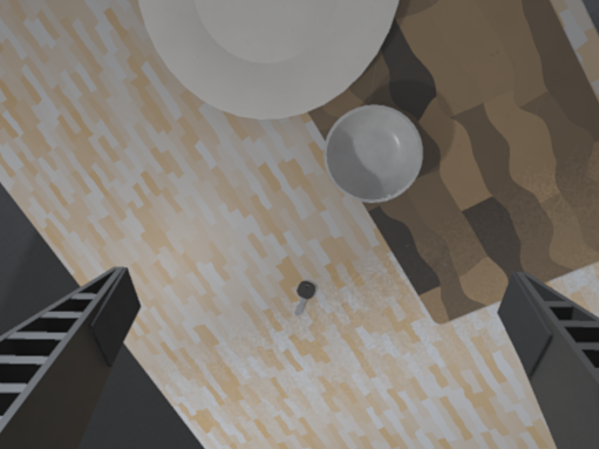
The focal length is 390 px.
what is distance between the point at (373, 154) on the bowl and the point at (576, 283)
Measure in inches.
9.8 in
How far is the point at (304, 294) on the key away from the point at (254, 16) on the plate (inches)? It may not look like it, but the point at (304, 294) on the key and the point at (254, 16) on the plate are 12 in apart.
12 in
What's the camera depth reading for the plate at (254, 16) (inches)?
14.7 in
